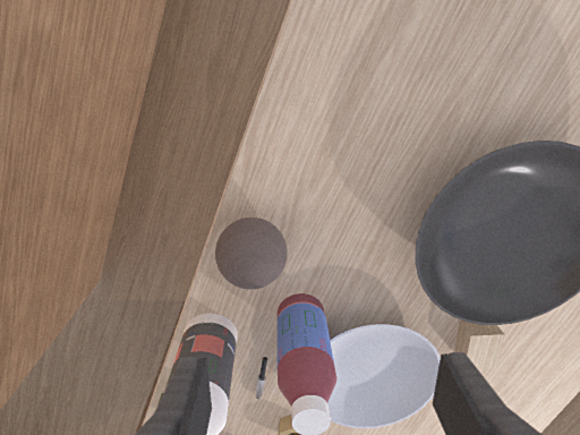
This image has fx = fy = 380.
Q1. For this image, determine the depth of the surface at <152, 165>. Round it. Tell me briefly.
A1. About 109 cm from the camera.

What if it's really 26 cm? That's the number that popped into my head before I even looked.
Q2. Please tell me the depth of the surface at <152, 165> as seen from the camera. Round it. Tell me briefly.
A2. Depth: 109 cm.

